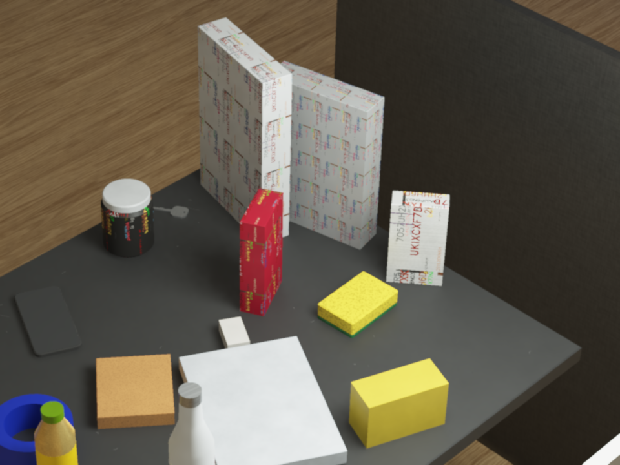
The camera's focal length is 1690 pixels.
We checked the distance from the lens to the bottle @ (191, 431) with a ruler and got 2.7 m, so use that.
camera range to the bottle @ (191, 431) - 2.7 m
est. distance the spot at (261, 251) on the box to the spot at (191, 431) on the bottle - 0.6 m
